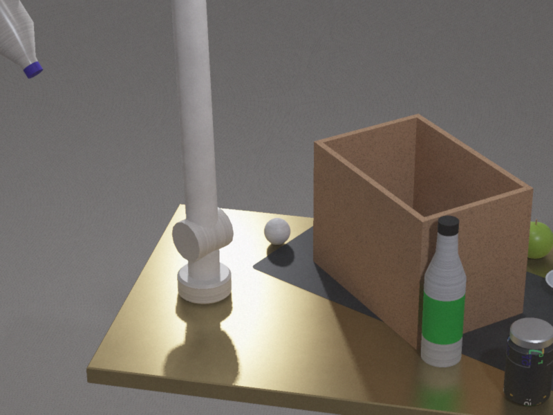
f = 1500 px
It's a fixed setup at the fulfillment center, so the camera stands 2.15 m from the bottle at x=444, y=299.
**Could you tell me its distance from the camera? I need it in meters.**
2.15 m

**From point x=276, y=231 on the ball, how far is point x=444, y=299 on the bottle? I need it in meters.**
0.43 m

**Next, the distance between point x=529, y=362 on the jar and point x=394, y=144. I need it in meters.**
0.51 m

